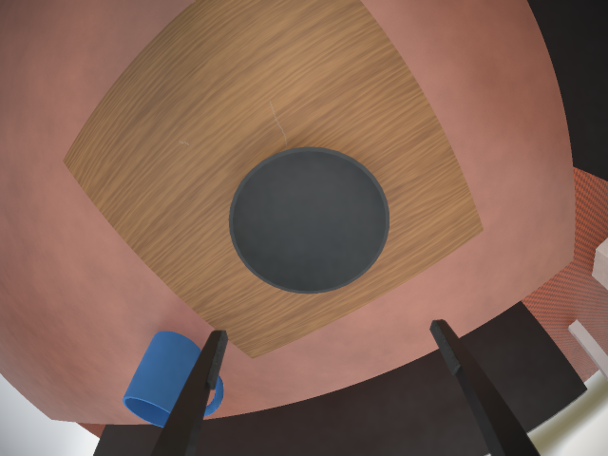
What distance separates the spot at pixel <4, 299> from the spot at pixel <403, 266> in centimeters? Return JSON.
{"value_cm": 68.7}
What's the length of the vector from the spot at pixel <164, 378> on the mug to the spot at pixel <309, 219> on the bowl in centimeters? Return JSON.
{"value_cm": 21.6}
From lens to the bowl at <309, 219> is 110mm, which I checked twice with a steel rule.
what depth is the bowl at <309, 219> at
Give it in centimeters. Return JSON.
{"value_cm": 11}
